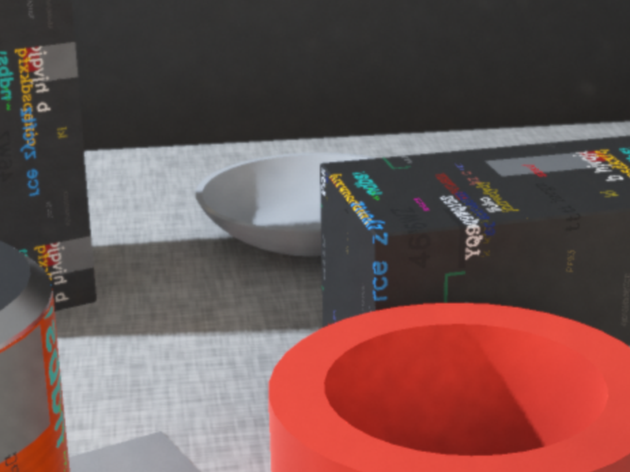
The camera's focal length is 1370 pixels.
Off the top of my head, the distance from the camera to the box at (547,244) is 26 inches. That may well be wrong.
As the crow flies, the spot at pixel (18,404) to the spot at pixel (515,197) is 8 inches.
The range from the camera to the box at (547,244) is 17 inches.
